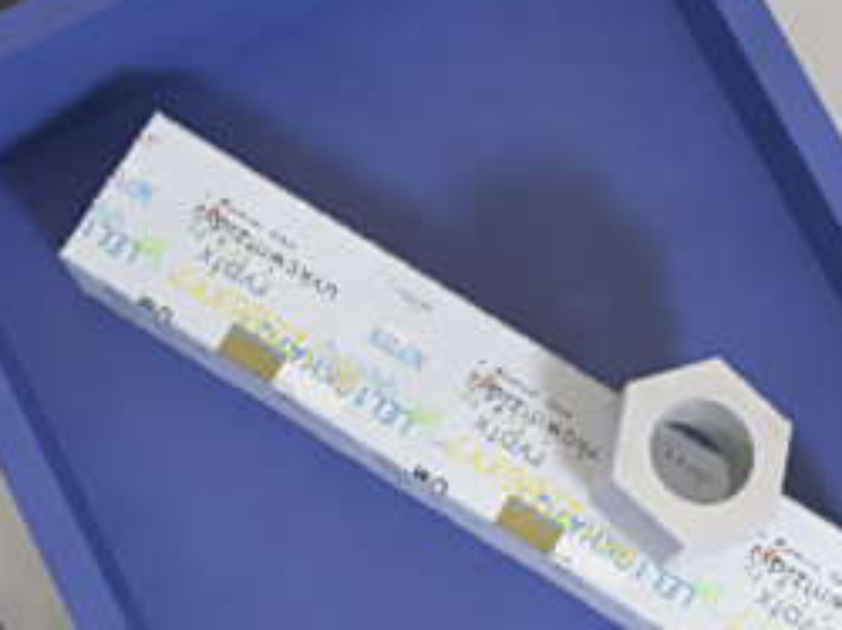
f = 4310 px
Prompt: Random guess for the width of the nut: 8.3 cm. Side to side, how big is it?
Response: 4.3 cm

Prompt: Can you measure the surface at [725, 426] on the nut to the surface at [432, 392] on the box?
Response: 6.9 cm

